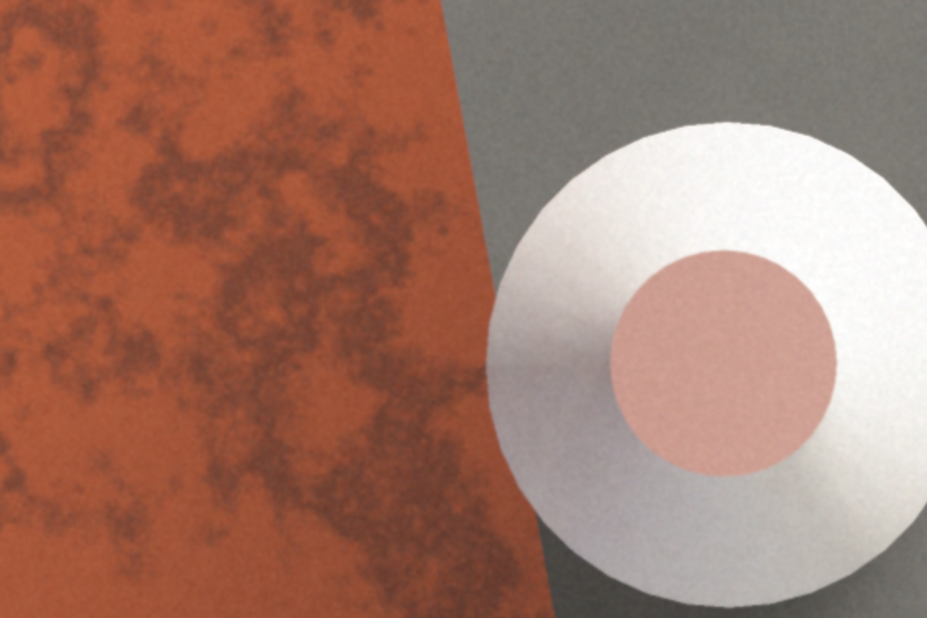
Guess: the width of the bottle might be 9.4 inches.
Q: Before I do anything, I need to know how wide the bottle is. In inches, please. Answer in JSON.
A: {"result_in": 2.7}
